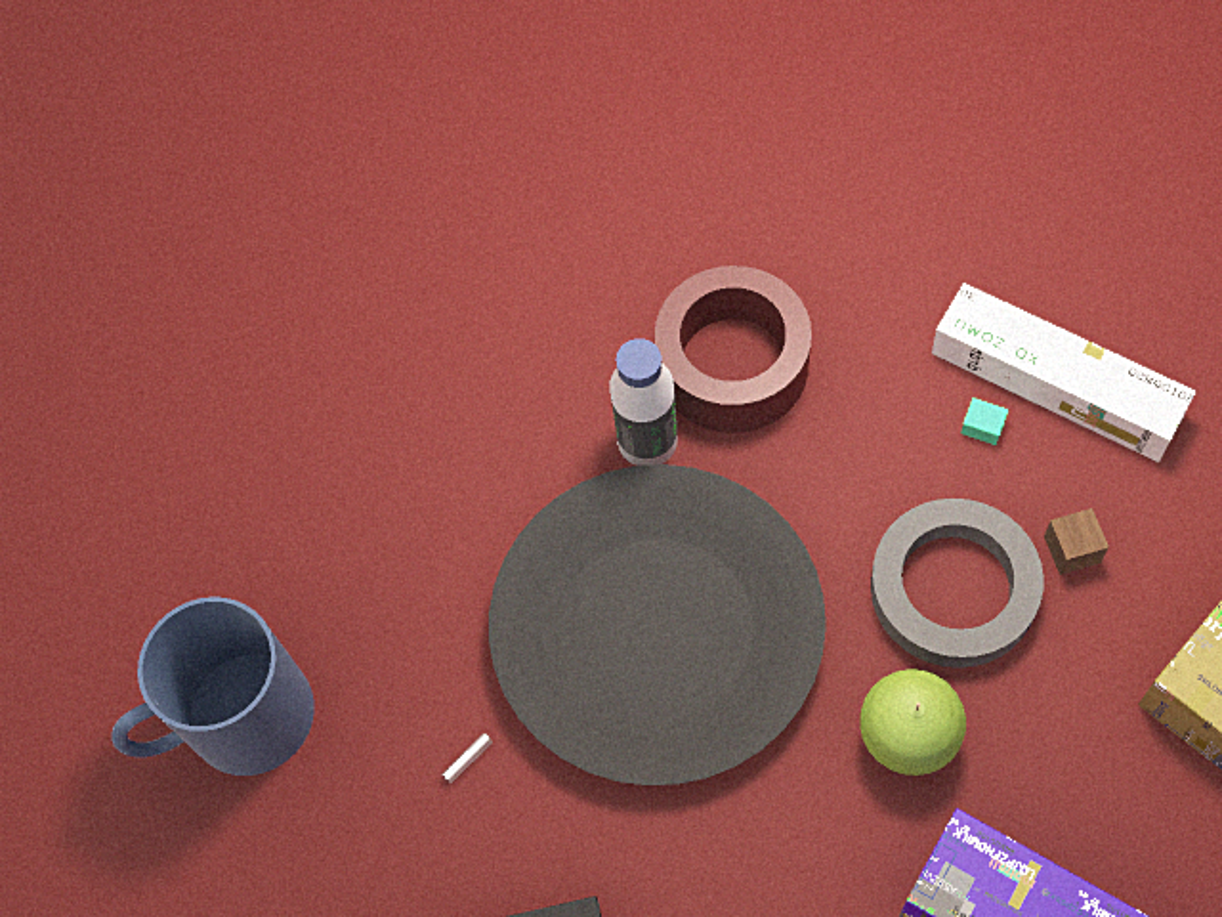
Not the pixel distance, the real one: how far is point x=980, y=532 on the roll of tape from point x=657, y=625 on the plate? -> around 0.23 meters
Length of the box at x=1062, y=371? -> around 0.18 meters
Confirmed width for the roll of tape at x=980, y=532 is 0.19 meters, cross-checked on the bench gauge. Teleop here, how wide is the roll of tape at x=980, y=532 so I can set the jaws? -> 0.19 meters
